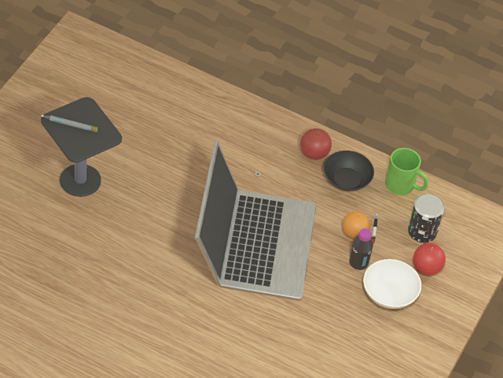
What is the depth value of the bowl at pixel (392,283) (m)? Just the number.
4.2
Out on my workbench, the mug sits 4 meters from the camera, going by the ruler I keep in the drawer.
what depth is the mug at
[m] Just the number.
4
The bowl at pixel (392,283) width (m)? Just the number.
0.13
